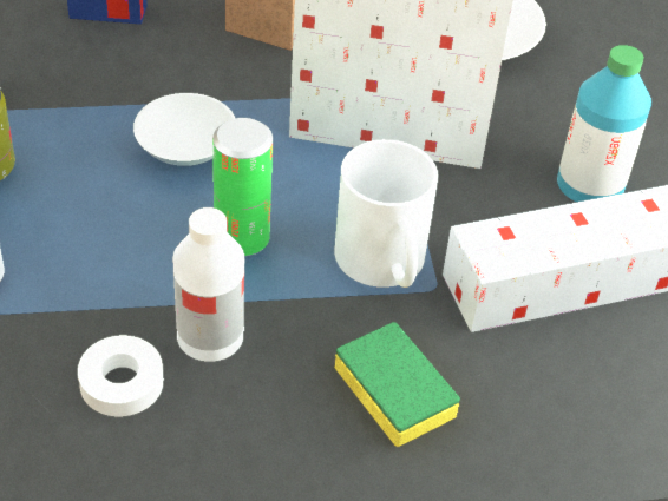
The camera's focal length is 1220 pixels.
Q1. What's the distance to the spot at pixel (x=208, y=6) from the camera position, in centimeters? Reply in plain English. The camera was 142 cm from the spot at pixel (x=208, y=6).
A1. Seen from the camera, the spot at pixel (x=208, y=6) lies at a depth of 142 centimetres.

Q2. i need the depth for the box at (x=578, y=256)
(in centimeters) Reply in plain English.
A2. The z-distance from the camera to the box at (x=578, y=256) is 108.5 centimetres.

